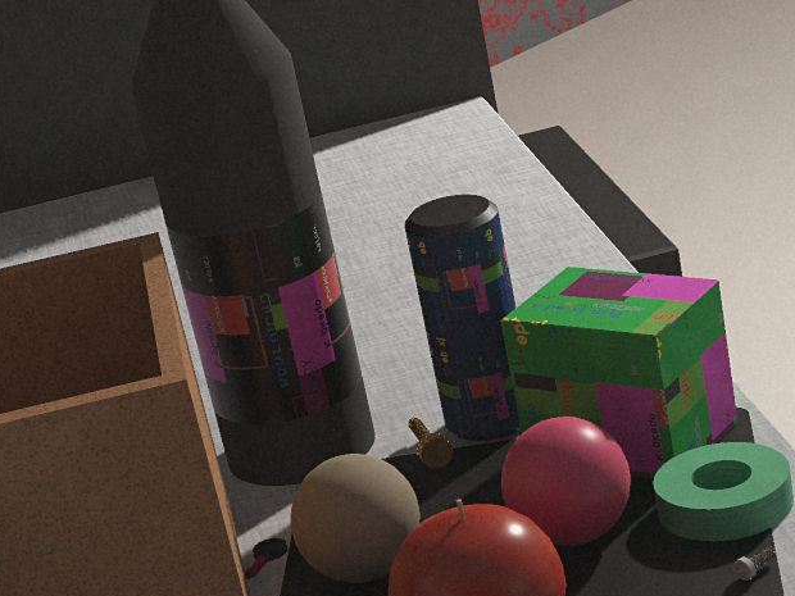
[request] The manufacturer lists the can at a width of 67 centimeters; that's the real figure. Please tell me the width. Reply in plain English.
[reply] 67 centimeters can't be right. It looks like about 5.1 centimeters.
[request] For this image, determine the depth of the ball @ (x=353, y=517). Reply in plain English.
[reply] Roughly 112.3 centimeters.
